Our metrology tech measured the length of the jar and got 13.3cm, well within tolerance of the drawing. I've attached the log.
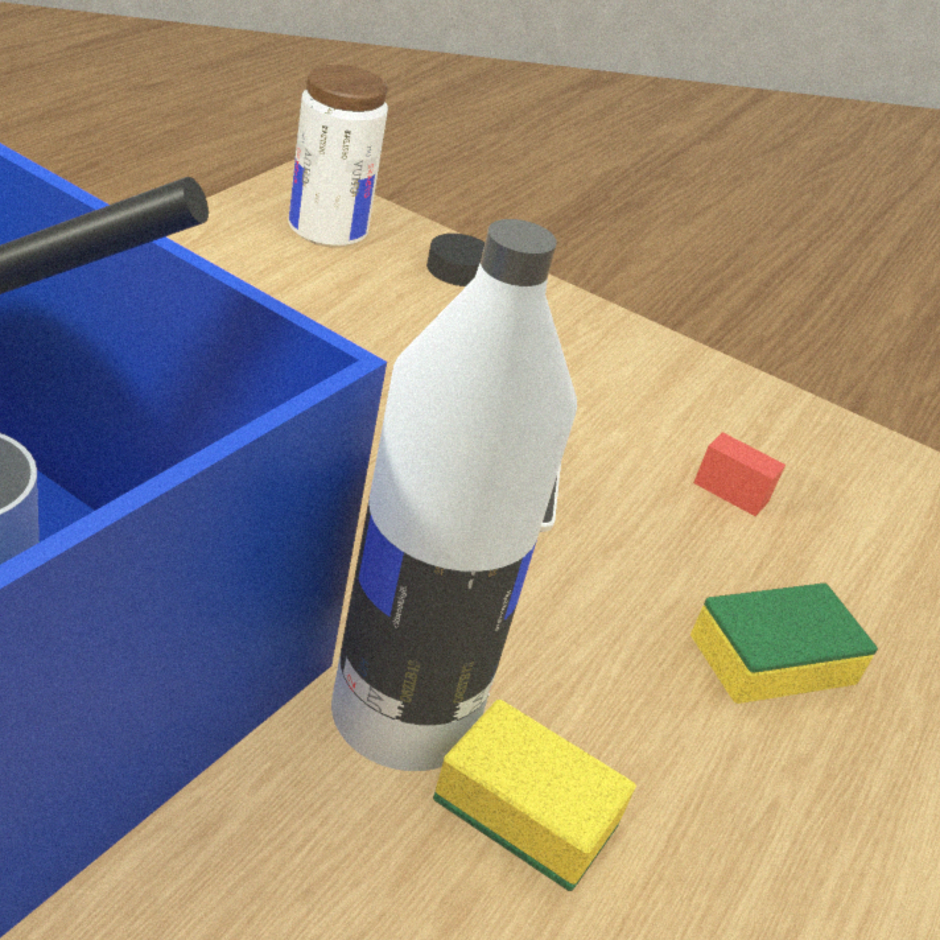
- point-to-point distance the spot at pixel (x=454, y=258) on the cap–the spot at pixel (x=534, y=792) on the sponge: 51.5cm
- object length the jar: 13.3cm
